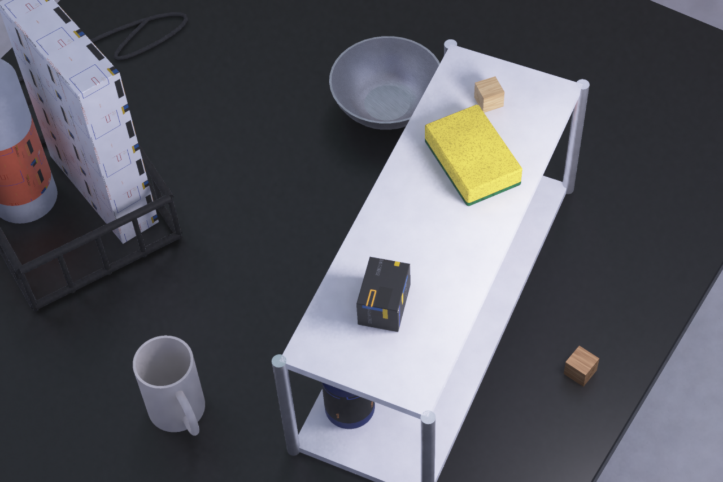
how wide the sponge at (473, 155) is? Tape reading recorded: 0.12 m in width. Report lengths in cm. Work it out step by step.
Real span ≈ 12.0 cm (your figure)
So the width is 12.0 cm.
